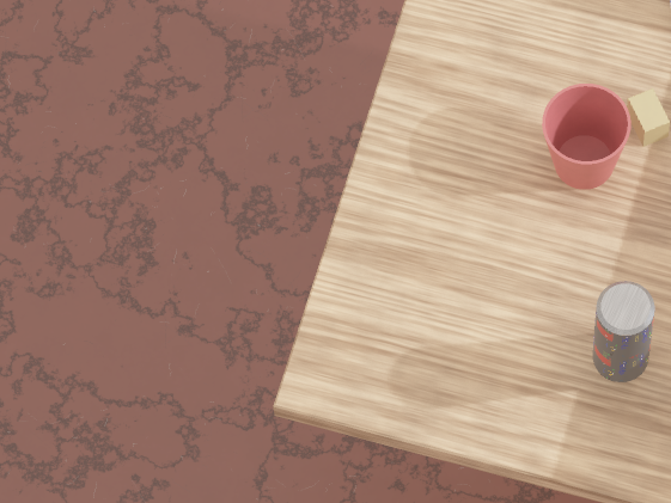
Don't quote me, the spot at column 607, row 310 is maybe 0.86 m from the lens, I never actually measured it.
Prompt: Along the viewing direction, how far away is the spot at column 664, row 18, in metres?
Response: 3.1 m

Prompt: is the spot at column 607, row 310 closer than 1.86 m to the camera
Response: no

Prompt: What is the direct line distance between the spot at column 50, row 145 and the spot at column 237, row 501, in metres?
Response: 0.51 m

